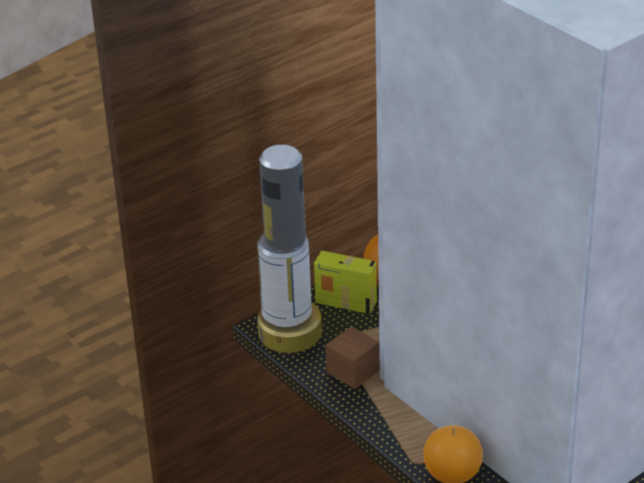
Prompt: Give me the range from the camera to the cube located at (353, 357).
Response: 6.8 feet

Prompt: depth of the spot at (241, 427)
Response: 9 feet

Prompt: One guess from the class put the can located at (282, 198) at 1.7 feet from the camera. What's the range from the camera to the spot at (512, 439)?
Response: 6.3 feet

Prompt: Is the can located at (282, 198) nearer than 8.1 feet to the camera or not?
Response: yes

